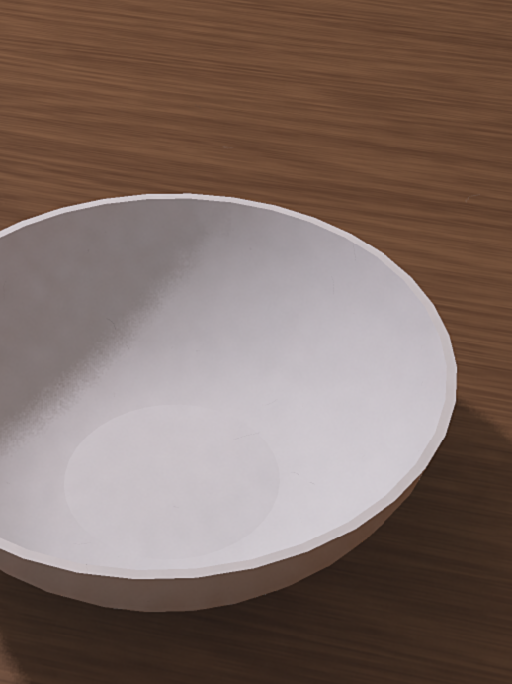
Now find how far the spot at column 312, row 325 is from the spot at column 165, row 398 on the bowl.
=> My estimate is 5.7 centimetres.
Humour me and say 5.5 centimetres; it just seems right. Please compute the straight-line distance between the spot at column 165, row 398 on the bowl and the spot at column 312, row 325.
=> approx 5.7 centimetres
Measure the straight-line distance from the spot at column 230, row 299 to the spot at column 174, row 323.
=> About 2.2 centimetres.
